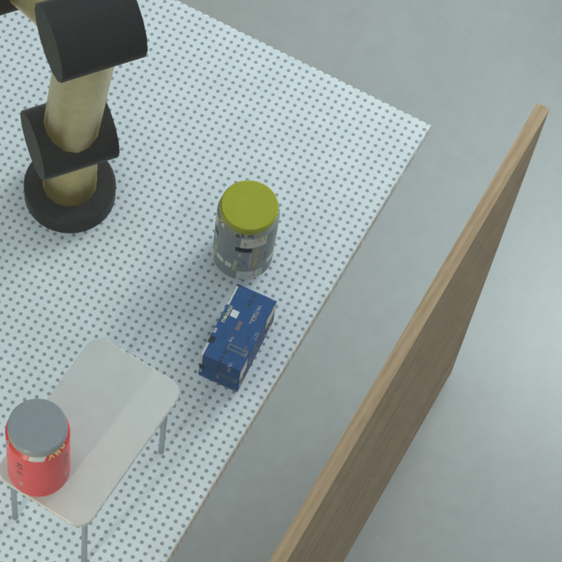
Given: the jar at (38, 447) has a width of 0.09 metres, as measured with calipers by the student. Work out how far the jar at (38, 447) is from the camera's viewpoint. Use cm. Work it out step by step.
Real span: about 9.0 cm (given)
Edges: (6, 447), (70, 447)
Apparent span = 70 - 6 = 64 px
Focal length: about 2230 px
Distance = focal length * real span / apparent span = 2230 * 9.0 / 64 = 313.6 cm
